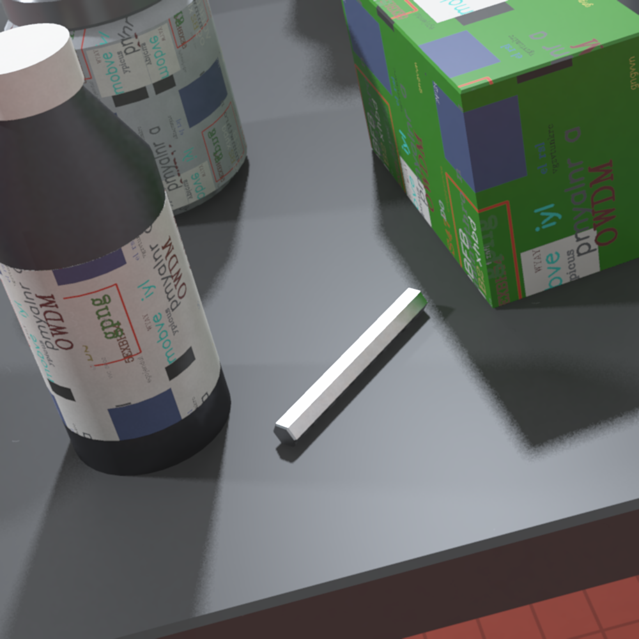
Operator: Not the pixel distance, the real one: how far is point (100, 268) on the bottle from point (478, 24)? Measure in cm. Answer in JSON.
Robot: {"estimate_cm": 15.1}
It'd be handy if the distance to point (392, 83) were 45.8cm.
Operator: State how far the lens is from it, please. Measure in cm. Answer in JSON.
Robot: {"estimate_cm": 45}
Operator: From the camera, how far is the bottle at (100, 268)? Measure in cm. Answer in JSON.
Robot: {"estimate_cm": 34.6}
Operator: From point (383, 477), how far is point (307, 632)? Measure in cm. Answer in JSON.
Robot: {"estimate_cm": 5}
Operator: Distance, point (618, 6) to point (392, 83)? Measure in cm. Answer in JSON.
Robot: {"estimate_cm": 8.7}
